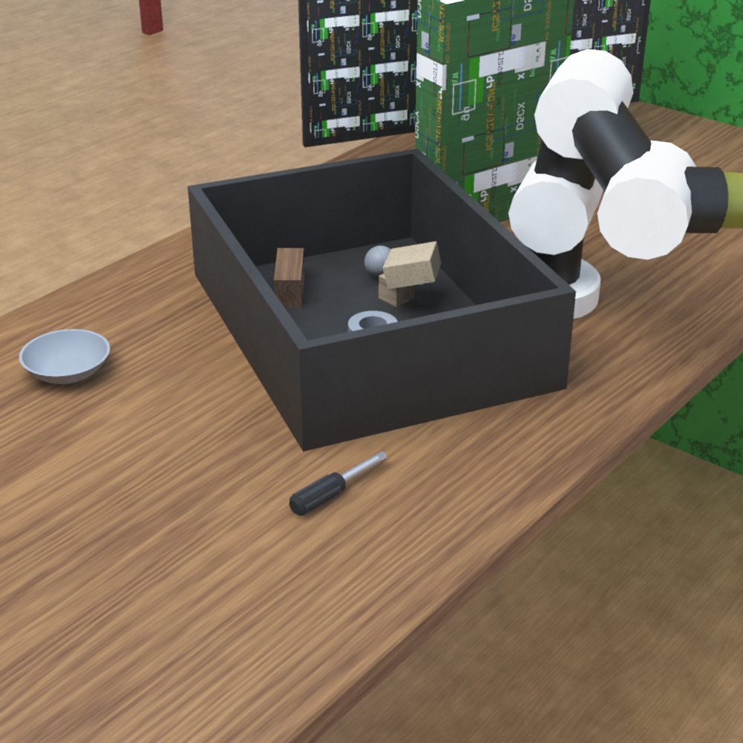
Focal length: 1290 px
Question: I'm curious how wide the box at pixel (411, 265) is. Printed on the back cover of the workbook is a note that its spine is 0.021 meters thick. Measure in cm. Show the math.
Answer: Depth ≈ 148.2 cm
Edge pixels: (384, 270), (440, 260)
Size in pixels = √((440 − 384)² + (270 − 260)²) = 57 px
Real size = depth × size in pixels / focal length = 148.2 × 57 / 1290 = 6.5 cm
